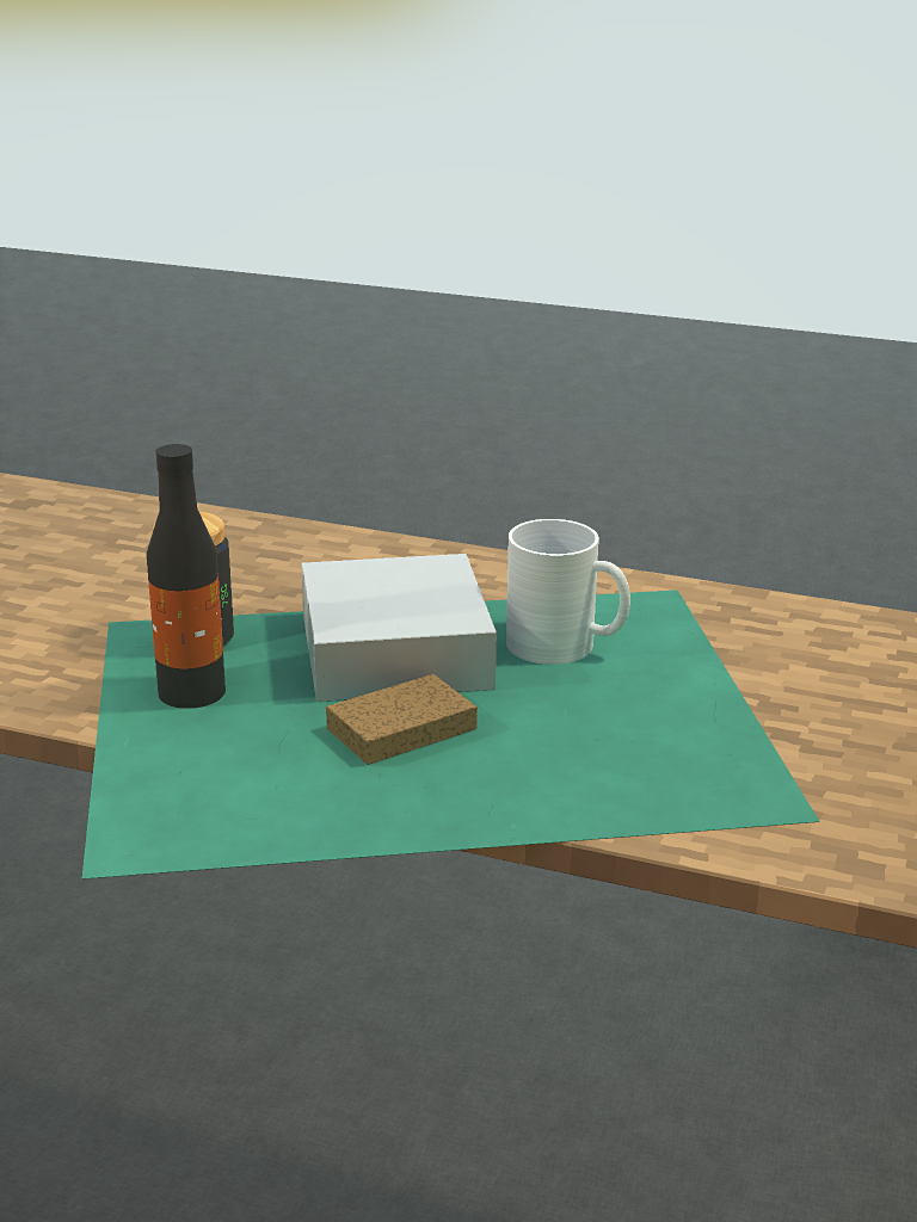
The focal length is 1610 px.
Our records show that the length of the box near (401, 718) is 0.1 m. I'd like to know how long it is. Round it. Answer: It's 0.1 m long.
